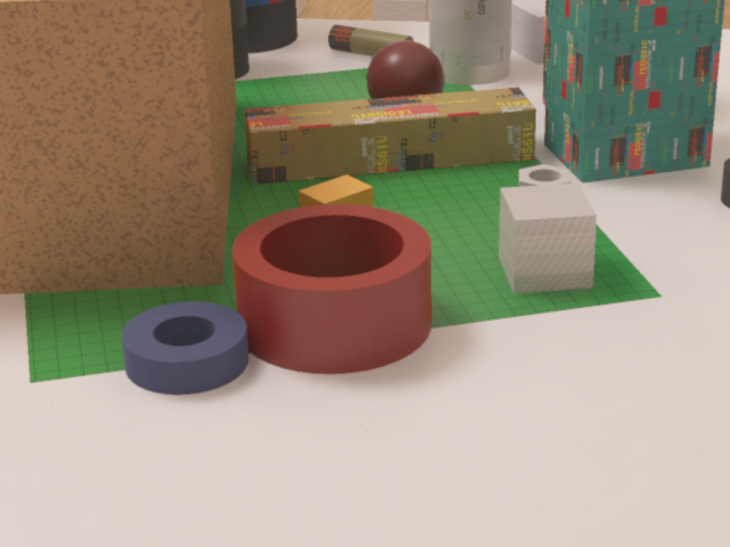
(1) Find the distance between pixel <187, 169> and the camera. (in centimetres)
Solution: approximately 80.6 cm
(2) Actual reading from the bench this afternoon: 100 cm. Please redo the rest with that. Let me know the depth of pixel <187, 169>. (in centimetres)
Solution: 100 cm
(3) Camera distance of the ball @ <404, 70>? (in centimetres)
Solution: approximately 127.9 cm
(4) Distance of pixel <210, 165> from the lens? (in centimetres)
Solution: approximately 100 cm
